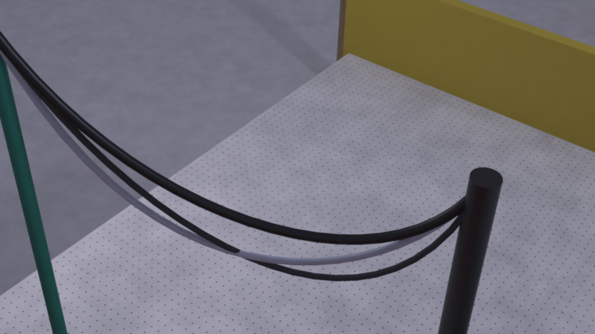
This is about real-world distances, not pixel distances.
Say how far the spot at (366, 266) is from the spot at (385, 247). 0.356 meters
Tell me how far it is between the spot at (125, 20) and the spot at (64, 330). 2.164 meters
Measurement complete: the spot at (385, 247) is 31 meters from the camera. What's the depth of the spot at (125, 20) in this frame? 2.827 meters
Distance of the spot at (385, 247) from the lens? That 31 meters doesn't fit this picture. I'd estimate 0.662 meters.
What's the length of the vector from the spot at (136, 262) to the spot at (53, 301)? 0.243 meters
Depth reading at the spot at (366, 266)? 1.013 meters
